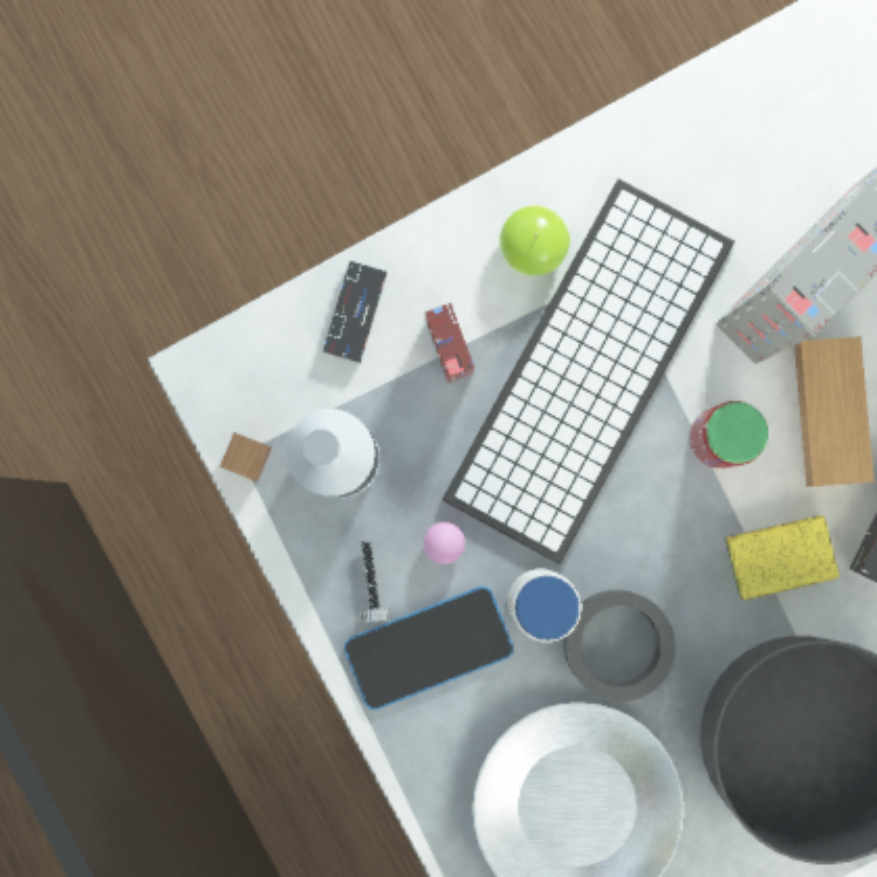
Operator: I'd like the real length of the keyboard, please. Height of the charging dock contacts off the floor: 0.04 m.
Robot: My estimate is 0.36 m.
